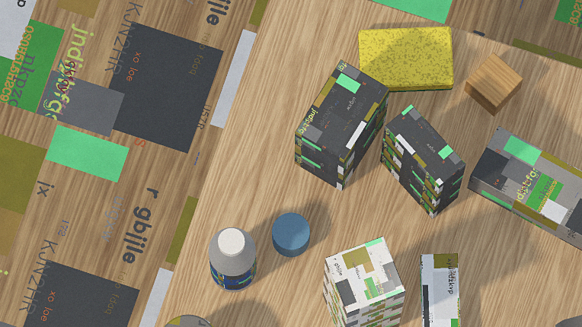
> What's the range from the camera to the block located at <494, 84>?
Close to 12.1 ft.
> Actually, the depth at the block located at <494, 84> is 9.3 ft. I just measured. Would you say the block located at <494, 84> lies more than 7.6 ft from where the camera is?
Yep.
